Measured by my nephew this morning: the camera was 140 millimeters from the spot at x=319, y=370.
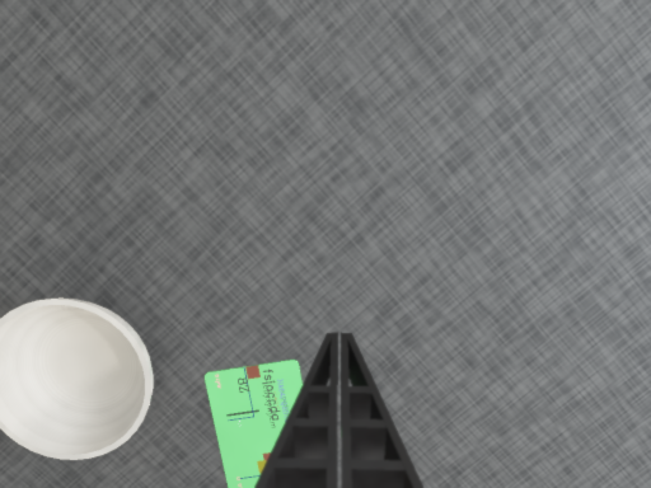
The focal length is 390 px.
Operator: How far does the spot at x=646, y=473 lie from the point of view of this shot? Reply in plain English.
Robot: The camera is 276 millimeters from the spot at x=646, y=473.
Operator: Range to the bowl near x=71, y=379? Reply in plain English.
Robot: 256 millimeters.
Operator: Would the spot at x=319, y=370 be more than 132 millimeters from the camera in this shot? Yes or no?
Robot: yes
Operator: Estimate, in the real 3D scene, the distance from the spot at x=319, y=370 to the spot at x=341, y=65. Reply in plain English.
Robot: 179 millimeters
